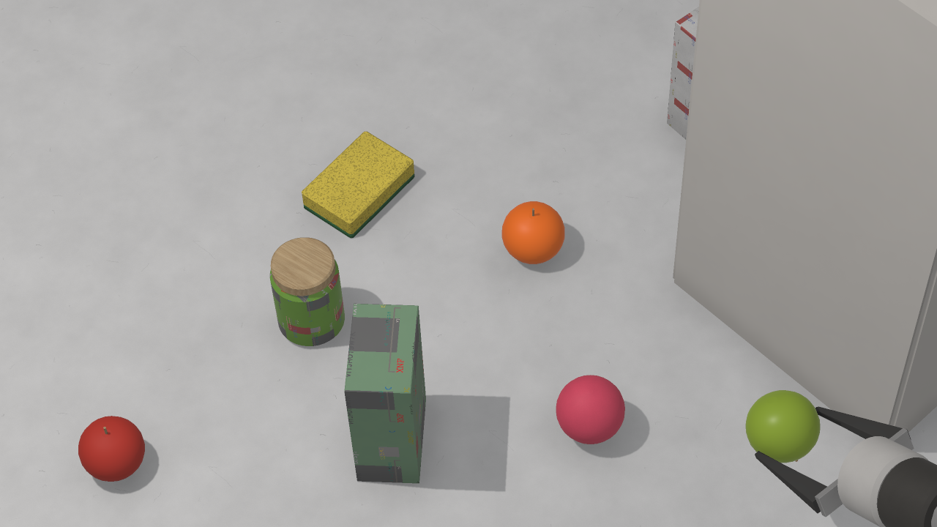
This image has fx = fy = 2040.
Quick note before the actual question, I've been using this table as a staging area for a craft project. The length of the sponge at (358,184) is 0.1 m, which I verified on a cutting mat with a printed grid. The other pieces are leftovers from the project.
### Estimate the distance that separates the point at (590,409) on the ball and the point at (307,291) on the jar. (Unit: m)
I get 0.27 m.

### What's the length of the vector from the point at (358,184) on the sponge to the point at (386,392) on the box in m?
I get 0.34 m.

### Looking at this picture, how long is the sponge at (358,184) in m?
0.1 m end to end.

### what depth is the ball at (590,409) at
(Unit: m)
It's 1.75 m away.

